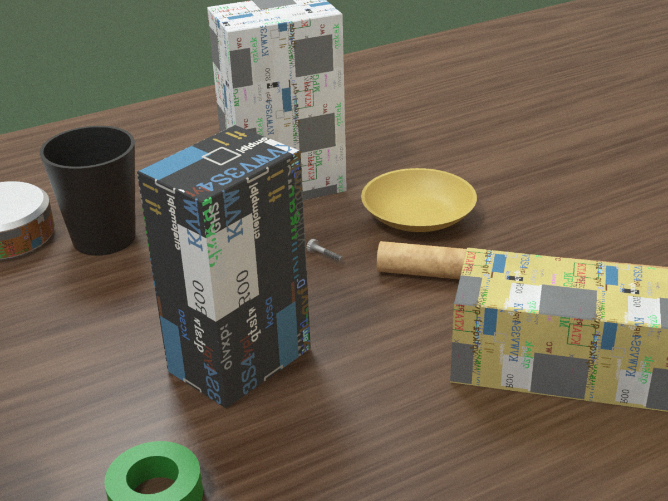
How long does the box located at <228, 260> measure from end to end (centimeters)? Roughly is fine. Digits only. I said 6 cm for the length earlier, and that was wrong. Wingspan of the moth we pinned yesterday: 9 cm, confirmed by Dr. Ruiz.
18
